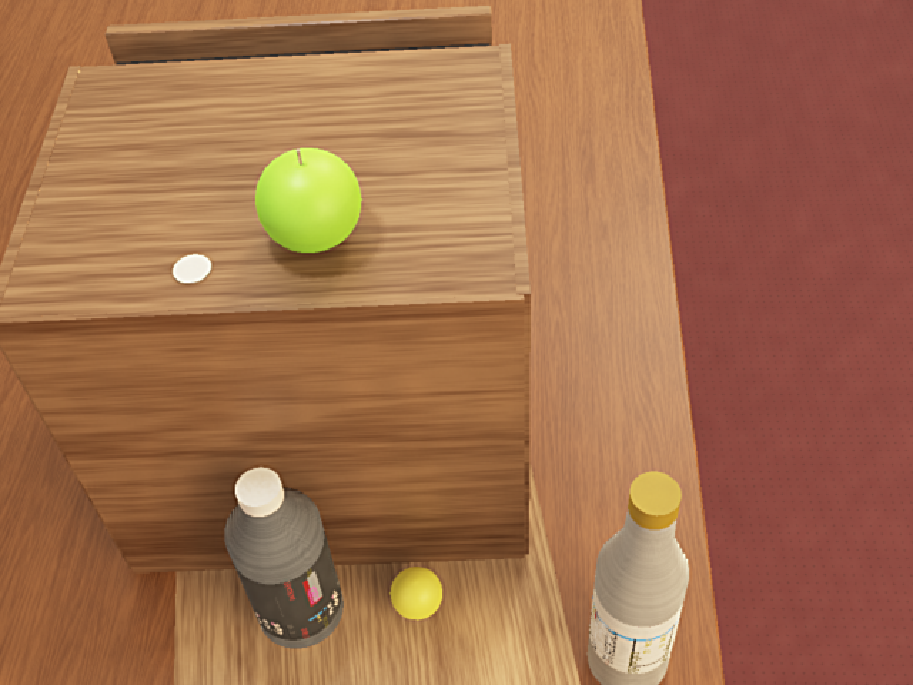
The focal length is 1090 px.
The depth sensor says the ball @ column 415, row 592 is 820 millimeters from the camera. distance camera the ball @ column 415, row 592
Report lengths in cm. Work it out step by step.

Distance from the camera = 82.0 cm (as stated)
So the depth is 82.0 cm.
